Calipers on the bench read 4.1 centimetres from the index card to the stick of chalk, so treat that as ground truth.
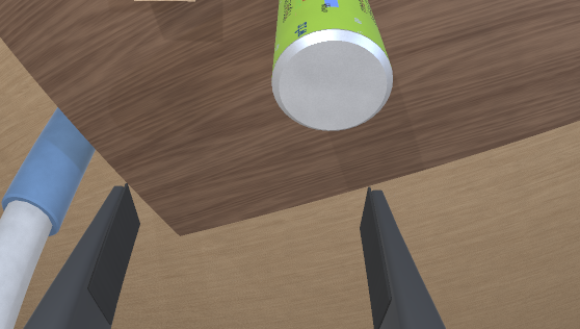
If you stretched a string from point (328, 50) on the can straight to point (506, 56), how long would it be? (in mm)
220 mm

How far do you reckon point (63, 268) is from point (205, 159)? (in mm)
347 mm

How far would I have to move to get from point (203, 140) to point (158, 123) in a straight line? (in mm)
47 mm

